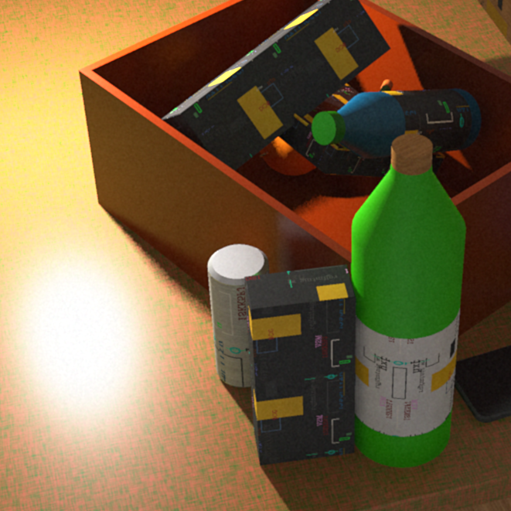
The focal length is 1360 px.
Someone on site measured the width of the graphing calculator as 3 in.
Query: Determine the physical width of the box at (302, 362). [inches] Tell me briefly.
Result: Approximately 3.4 in.
